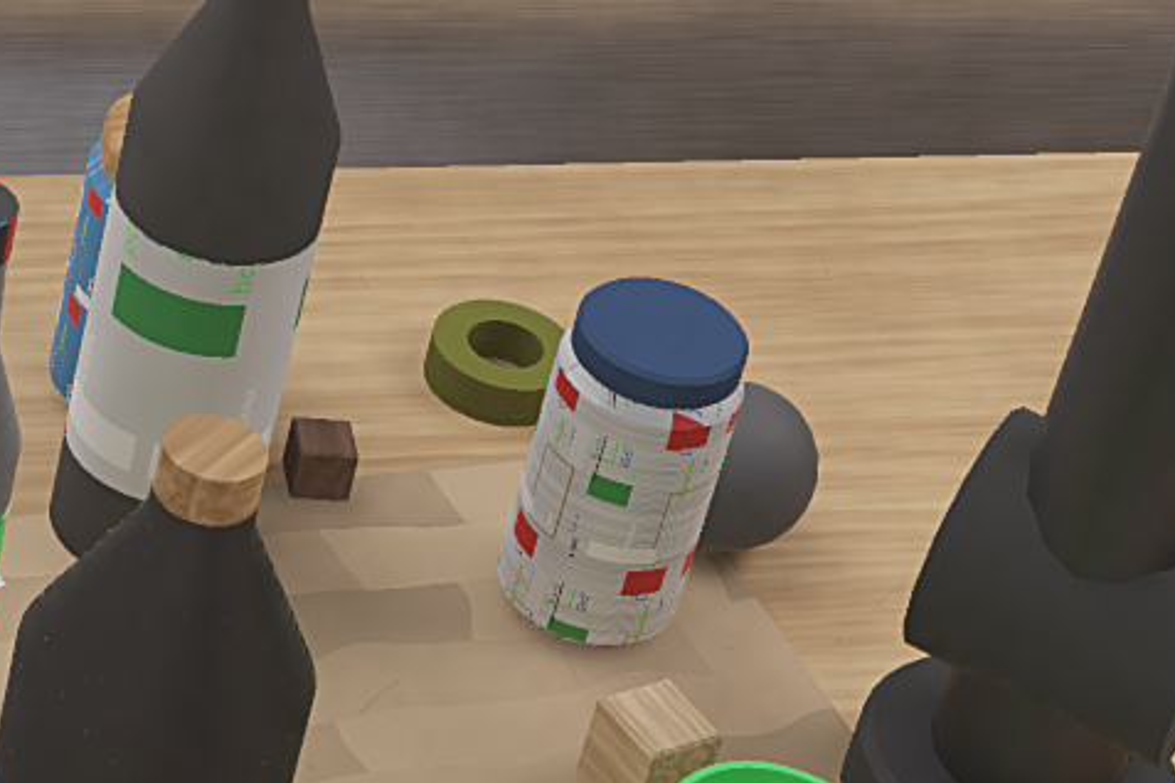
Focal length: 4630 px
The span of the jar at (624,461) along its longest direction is 14 cm.
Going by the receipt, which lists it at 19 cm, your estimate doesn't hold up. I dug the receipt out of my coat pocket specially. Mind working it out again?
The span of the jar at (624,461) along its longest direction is 19 cm.
